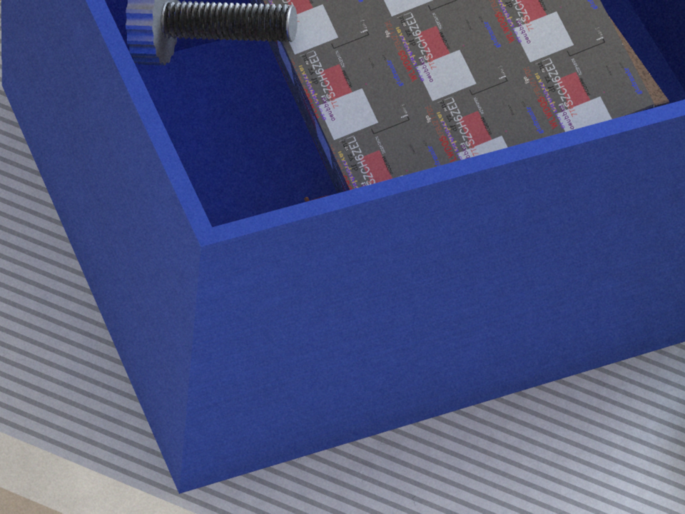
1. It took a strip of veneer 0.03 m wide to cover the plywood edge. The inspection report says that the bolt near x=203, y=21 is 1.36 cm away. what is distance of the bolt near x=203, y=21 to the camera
1.36 cm can't be right. It looks like about 1.36 m.
